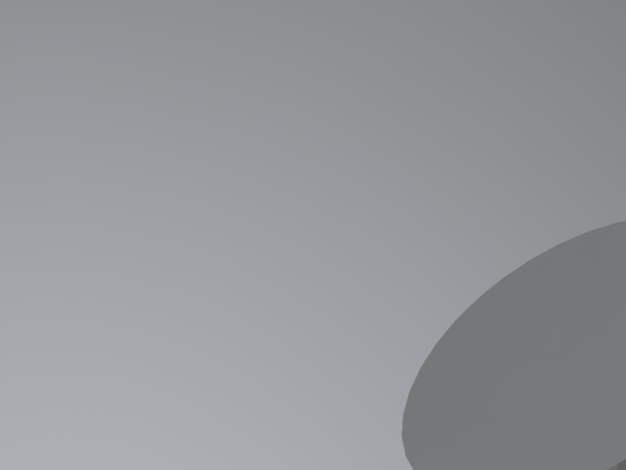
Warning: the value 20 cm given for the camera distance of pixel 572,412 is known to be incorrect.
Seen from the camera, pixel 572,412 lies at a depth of 56 cm.
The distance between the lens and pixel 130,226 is 81 cm.
